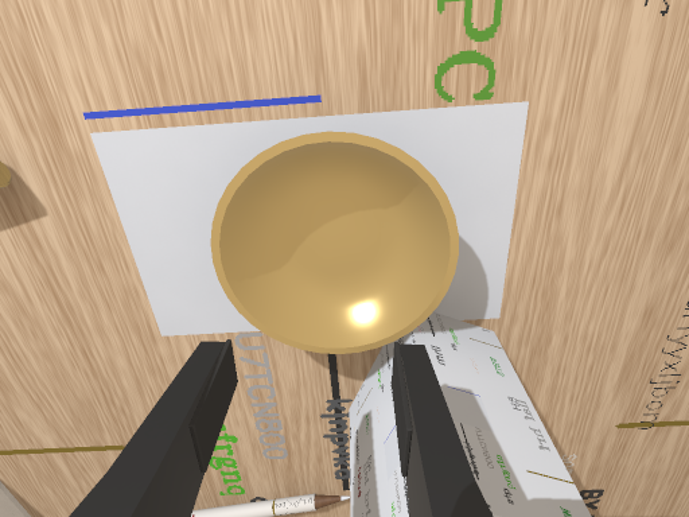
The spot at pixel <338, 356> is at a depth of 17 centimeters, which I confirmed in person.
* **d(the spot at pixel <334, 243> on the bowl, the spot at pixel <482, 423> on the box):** 7.3 centimeters
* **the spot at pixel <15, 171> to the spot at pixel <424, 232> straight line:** 13.8 centimeters
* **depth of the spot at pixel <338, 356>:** 17 centimeters
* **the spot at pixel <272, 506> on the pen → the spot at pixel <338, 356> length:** 10.5 centimeters
